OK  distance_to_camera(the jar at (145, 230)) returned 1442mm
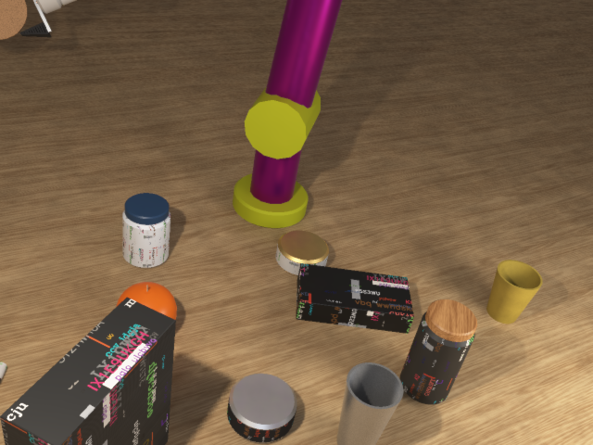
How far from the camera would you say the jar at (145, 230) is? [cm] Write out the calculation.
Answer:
Depth = 144.2 cm (your figure)
So the depth is 144.2 cm.
